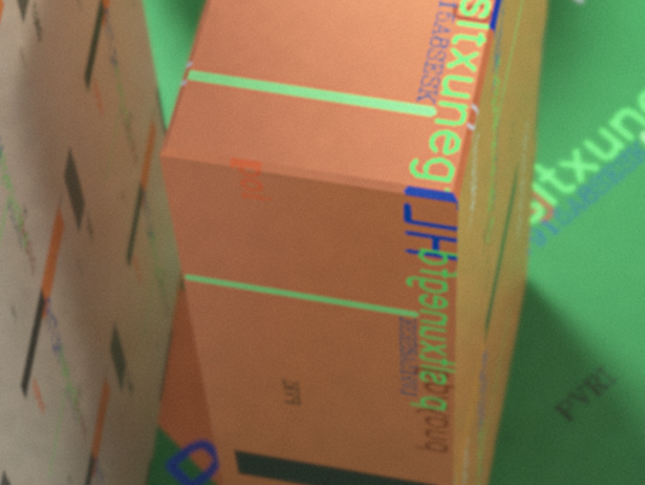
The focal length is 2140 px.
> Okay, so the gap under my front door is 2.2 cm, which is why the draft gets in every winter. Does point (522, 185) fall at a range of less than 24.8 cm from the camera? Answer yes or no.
No.
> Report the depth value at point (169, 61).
Estimated at 46.7 cm.
